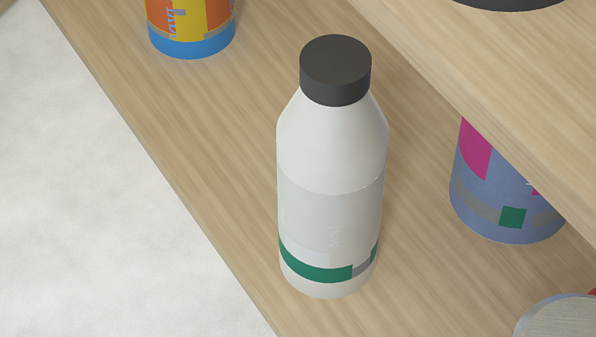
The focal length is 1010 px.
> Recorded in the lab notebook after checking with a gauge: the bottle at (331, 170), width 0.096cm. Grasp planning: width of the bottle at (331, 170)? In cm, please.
I think there's been a mix-up: it looks like 4.9cm, not 0.096cm.
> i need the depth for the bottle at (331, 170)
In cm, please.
43.3cm
